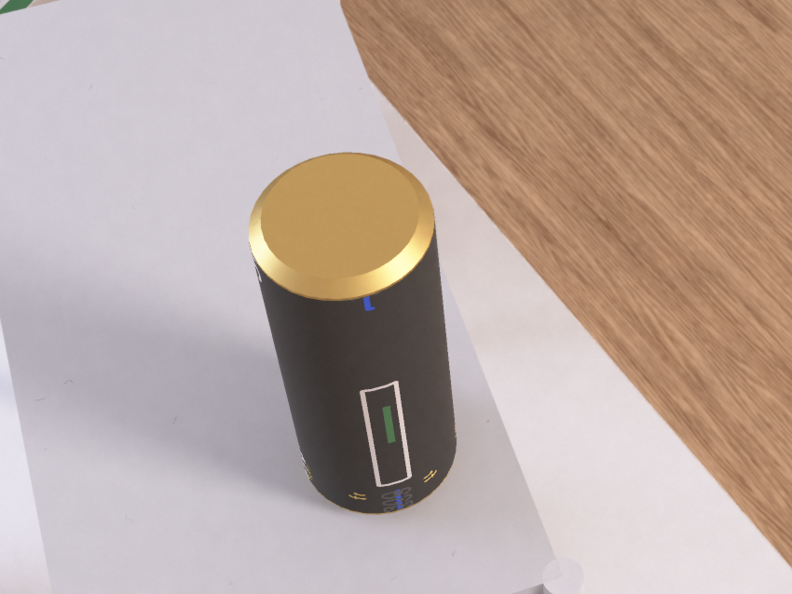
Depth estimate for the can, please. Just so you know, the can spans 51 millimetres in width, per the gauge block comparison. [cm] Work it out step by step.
True size ≈ 5.1 cm (from the question)
Opposite edges: (274, 342), (444, 325)
Size in the image = √((444 − 274)² + (342 − 325)²) = 171 px
Focal length ≈ 1690 px
Distance from the camera = focal length × true size ÷ size in the image = 1690 × 5.1 ÷ 171 = 50.4 cm
